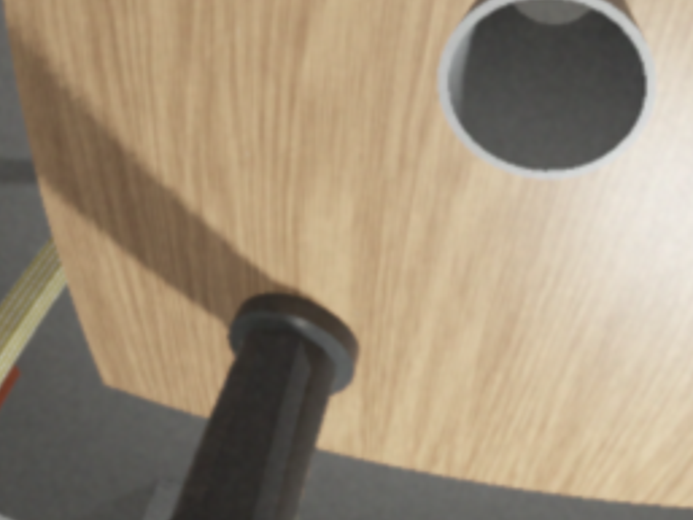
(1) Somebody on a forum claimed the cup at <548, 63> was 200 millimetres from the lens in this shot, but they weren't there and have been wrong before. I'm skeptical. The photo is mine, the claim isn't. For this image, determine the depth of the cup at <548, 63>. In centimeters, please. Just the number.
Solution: 25.1
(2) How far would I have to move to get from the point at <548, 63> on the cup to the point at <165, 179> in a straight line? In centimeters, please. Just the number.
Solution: 24.5
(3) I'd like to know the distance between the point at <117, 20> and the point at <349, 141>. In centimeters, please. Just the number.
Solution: 14.1
